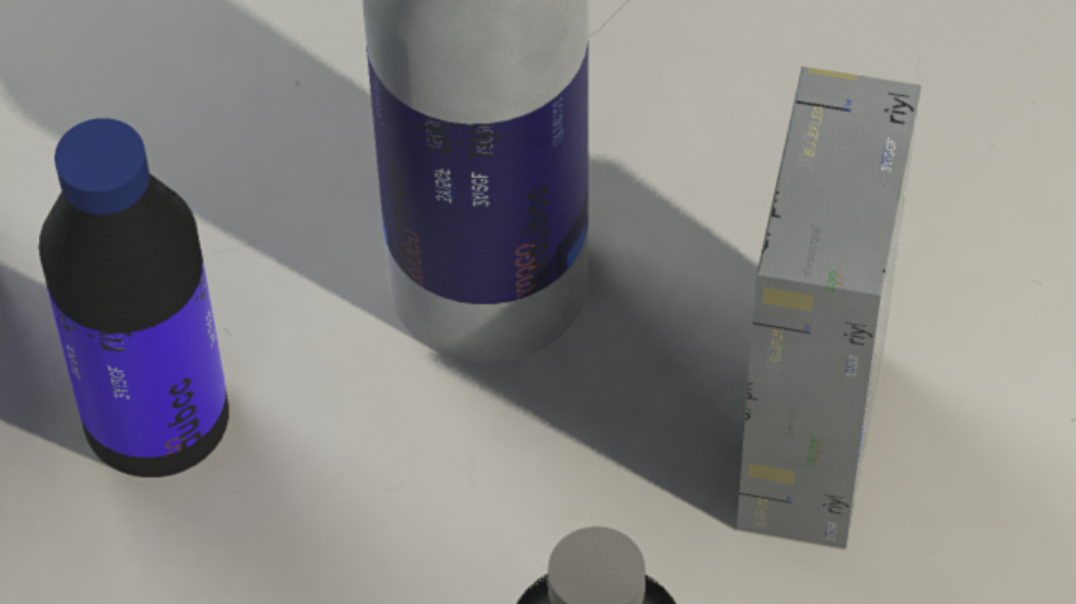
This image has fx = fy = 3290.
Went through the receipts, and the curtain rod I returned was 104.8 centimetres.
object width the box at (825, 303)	4.3 centimetres
